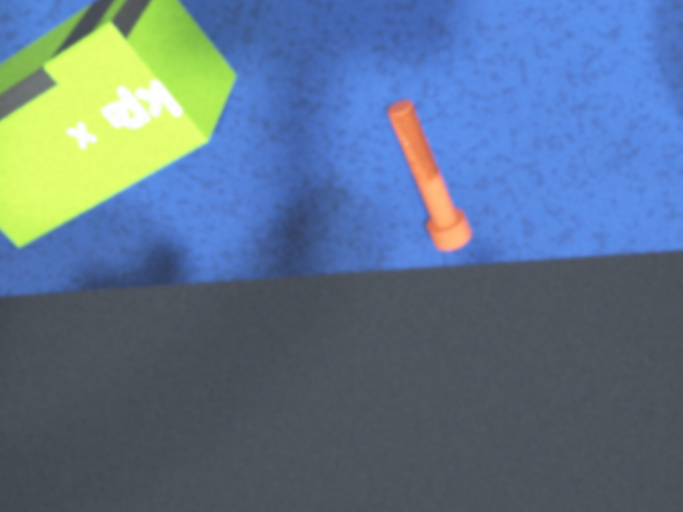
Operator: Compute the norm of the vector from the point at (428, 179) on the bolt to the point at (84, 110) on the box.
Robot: Going straight from the point at (428, 179) on the bolt to the point at (84, 110) on the box covers 103 millimetres.
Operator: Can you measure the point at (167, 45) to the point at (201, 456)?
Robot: The Euclidean distance from the point at (167, 45) to the point at (201, 456) measures 1144 millimetres.
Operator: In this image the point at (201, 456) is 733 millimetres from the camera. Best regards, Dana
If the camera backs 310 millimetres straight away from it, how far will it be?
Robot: That would be 1043 millimetres.
